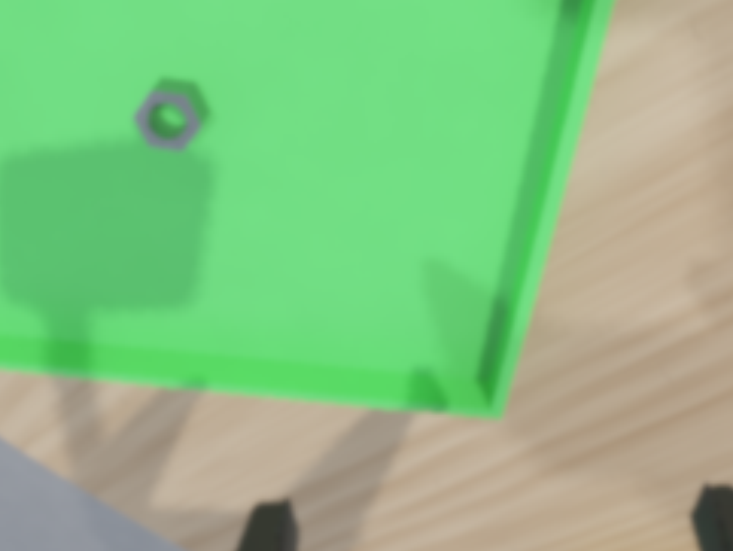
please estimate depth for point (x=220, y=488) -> 29.5 centimetres
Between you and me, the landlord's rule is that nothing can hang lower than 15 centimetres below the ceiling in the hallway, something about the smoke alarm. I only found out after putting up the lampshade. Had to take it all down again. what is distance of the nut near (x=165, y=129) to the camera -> 18.4 centimetres
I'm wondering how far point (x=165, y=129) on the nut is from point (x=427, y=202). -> 7.2 centimetres
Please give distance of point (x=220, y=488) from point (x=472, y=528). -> 10.9 centimetres
